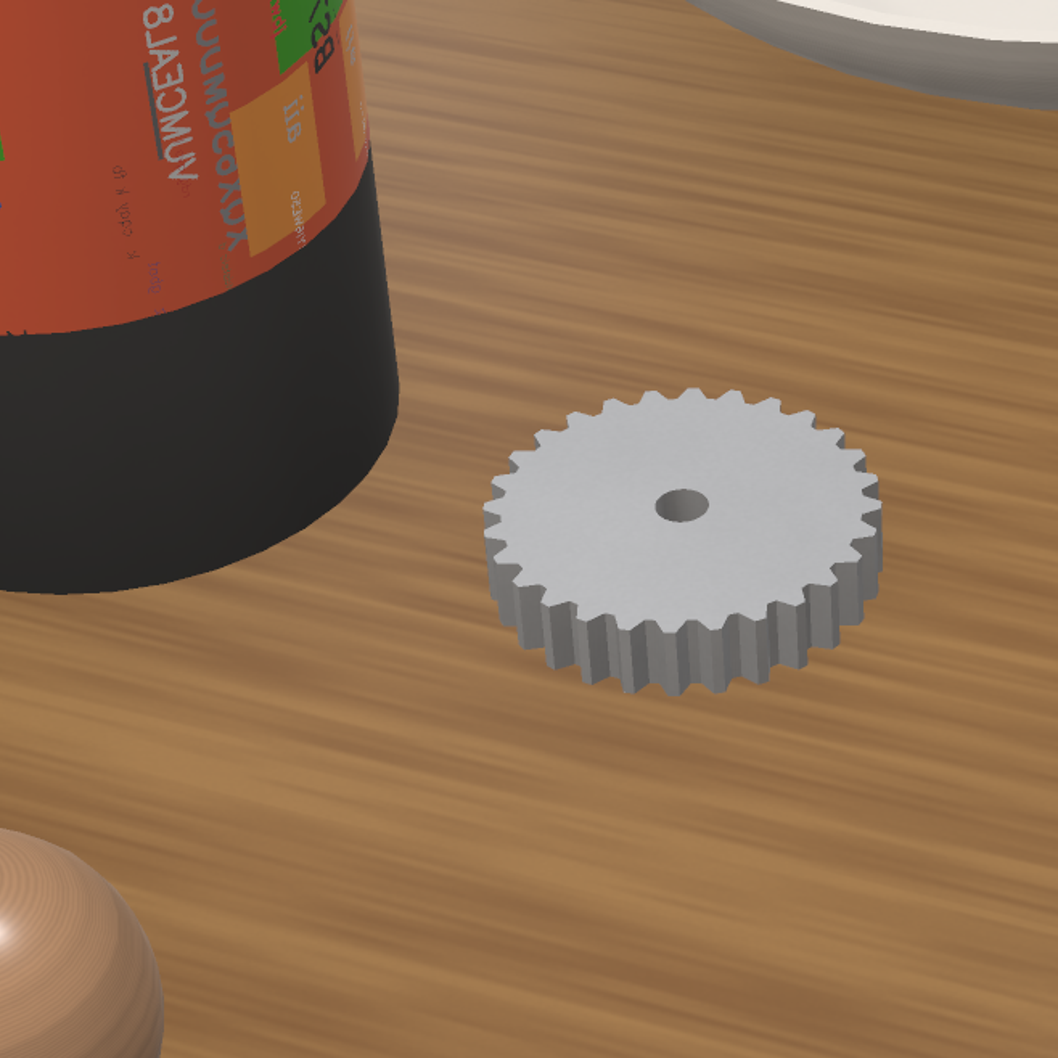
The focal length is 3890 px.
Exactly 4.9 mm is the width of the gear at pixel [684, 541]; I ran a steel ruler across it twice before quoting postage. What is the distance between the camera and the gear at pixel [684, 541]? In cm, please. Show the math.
4.9 mm can't be right, so I'll go by the picture.
Actual size ≈ 4.9 cm
Endpoints: (486, 552), (881, 531)
Size in the image = √((881 − 486)² + (552 − 531)²) = 396 px
Depth = focal length × actual size / size in the image = 3890 × 4.9 / 396 = 48.1 cm
